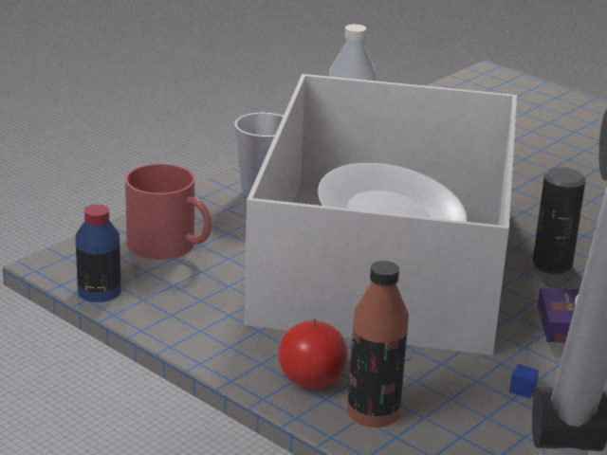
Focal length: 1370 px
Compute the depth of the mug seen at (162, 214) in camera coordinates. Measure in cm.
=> Approx. 175.8 centimetres.
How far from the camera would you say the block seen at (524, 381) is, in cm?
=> Approx. 153.9 centimetres.
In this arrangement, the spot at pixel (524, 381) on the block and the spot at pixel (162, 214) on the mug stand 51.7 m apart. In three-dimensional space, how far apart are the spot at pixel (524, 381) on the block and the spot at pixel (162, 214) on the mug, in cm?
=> Roughly 51.7 centimetres. The 51.7 m figure must have the wrong number or unit.
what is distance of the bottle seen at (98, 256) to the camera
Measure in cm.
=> Approx. 165.8 centimetres.
